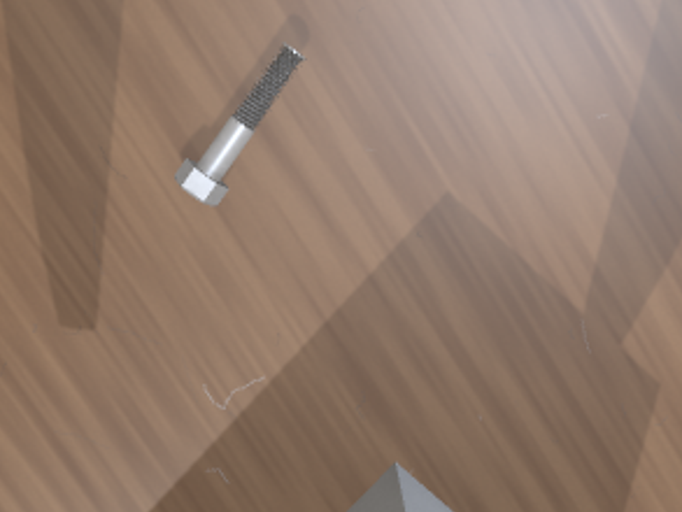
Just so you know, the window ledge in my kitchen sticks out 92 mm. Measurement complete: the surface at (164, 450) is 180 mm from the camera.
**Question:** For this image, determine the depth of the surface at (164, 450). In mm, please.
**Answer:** 180 mm.

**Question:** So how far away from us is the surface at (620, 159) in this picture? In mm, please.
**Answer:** 173 mm.

